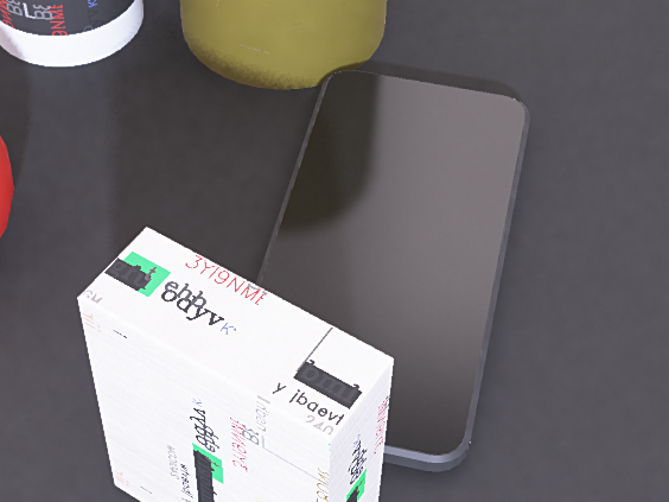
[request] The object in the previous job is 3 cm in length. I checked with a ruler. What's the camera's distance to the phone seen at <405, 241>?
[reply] about 43 cm
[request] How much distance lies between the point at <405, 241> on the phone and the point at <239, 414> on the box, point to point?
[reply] about 14 cm
